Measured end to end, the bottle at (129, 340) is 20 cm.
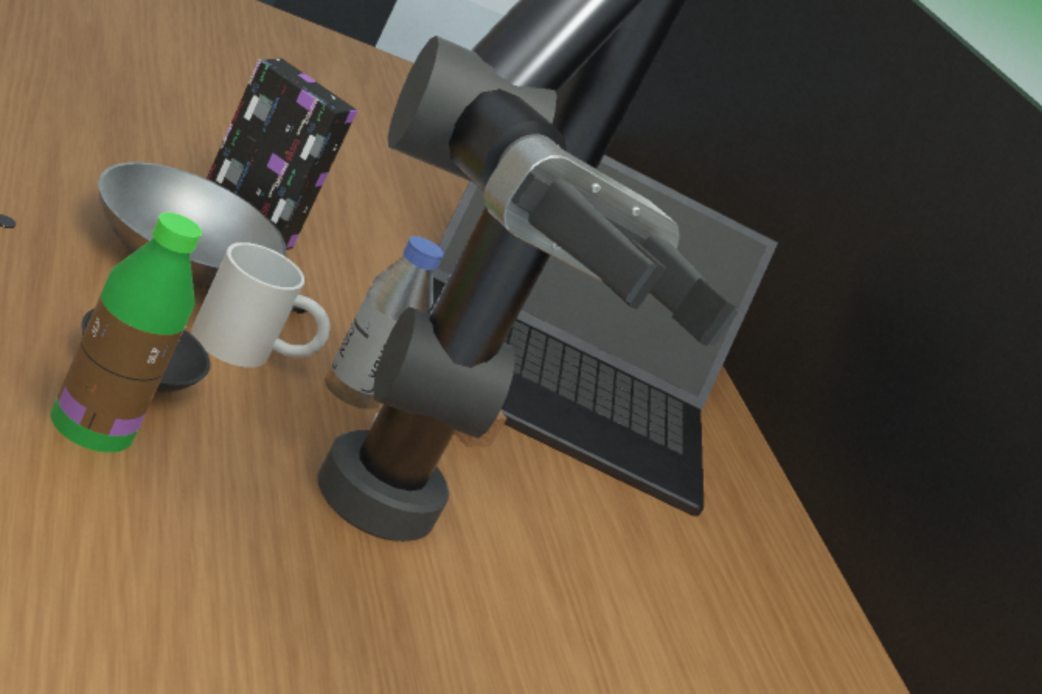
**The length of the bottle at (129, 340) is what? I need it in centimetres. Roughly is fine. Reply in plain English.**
20 cm end to end.

